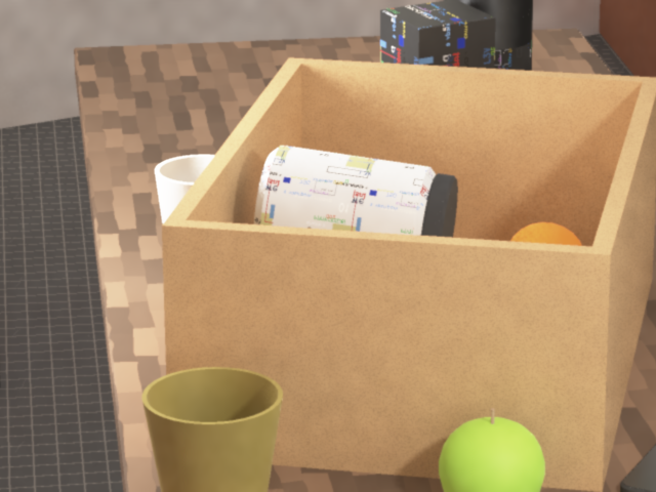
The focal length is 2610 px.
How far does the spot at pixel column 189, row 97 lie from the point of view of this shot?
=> 258 cm
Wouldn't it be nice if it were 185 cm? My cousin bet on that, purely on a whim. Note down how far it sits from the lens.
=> 258 cm
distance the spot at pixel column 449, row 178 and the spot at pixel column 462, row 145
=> 23 cm
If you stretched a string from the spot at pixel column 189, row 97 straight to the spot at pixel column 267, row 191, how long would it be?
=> 74 cm
